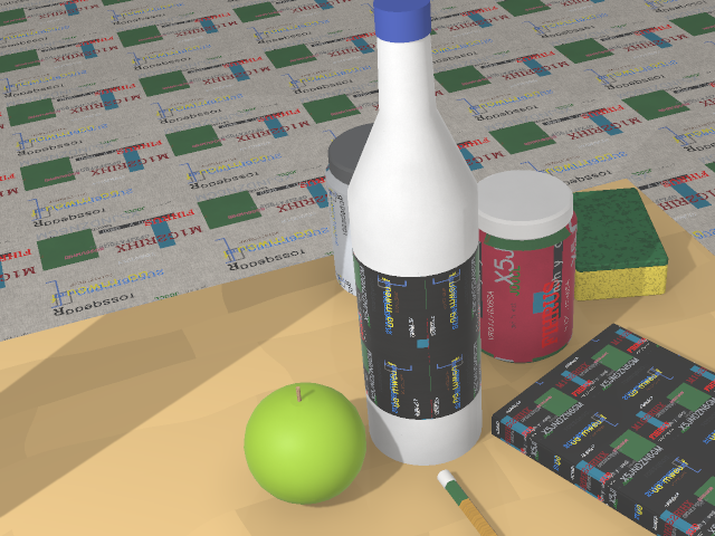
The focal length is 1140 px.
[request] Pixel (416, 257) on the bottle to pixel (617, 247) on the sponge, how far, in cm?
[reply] roughly 27.5 cm
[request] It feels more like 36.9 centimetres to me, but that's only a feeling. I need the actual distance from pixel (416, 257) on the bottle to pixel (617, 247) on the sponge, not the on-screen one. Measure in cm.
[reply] roughly 27.5 cm
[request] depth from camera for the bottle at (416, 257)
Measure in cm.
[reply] roughly 64.8 cm
